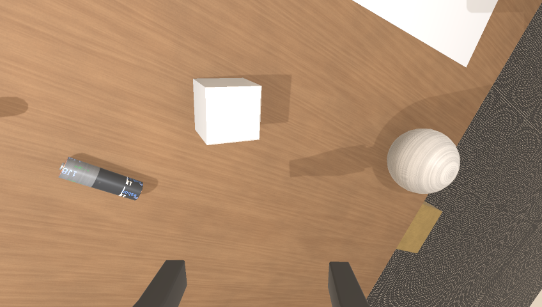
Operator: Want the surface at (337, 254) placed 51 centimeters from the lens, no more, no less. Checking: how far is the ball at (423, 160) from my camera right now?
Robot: 28.3 centimeters.
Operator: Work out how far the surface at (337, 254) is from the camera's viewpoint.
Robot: 36.3 centimeters.
